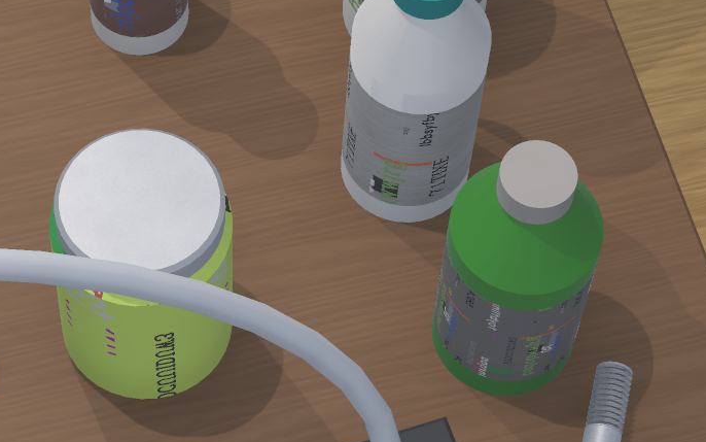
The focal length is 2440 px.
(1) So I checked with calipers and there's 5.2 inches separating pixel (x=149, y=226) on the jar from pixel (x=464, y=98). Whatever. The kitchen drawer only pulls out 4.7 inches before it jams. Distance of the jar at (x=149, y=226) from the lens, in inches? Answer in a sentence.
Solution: The depth at the jar at (x=149, y=226) is 33.7 inches.
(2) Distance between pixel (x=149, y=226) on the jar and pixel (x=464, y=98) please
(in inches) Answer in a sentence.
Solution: In the real scene, pixel (x=149, y=226) on the jar and pixel (x=464, y=98) are separated by 5.2 inches, point to point.
